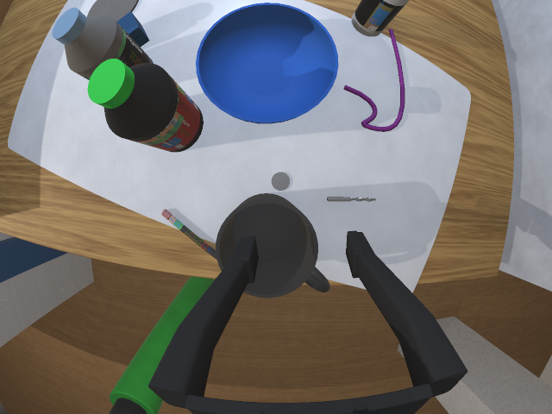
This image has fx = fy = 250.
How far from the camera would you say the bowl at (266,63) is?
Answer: 25 cm.
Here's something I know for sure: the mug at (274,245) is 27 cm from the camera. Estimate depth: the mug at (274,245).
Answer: 27 cm.
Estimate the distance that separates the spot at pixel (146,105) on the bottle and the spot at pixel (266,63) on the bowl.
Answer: 15.9 cm.
